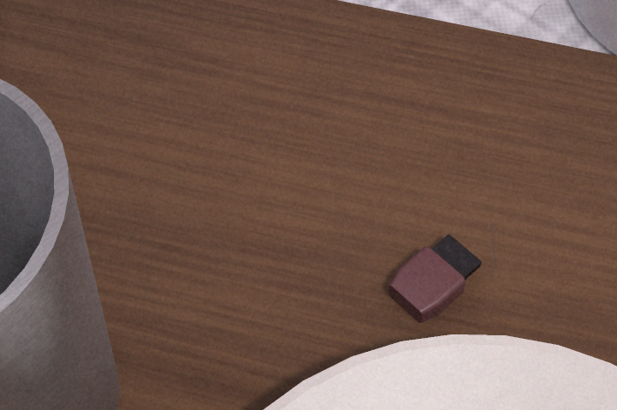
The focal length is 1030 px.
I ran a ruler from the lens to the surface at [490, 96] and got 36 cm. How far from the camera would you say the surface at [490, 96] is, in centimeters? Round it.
The camera is 36 cm from the surface at [490, 96].
